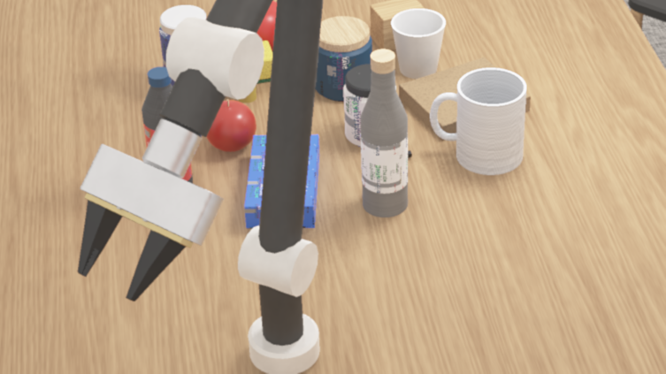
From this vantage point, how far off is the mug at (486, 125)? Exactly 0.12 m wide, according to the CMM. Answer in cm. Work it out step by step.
Actual size = 12.0 cm (from the question)
Edges: (429, 118), (524, 123)
Size in the image = √((524 − 429)² + (123 − 118)²) = 95 px
Focal length ≈ 1510 px
Depth = focal length × actual size / size in the image = 1510 × 12.0 / 95 = 190.7 cm
